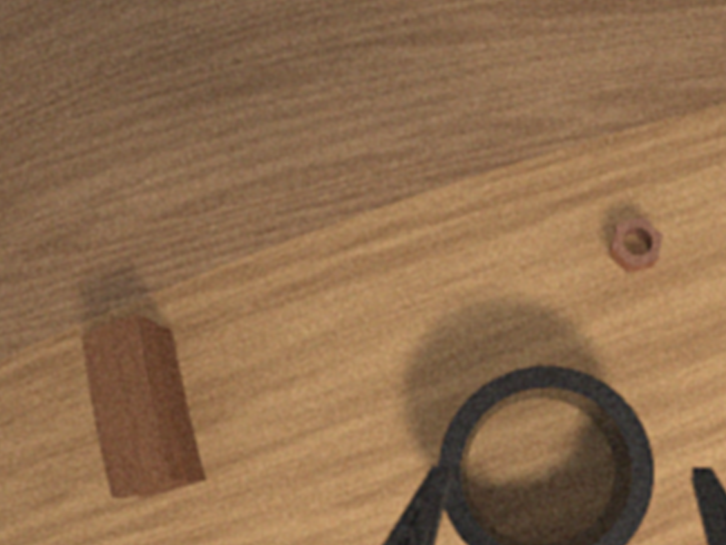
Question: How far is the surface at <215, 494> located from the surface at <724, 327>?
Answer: Around 294 mm.

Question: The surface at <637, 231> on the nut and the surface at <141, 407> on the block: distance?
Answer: Around 277 mm.

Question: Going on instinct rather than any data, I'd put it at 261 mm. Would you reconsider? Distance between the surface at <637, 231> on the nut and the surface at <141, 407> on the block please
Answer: Around 277 mm.

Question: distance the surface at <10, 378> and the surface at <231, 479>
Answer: Around 175 mm.

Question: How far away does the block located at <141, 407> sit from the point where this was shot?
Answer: Around 320 mm.

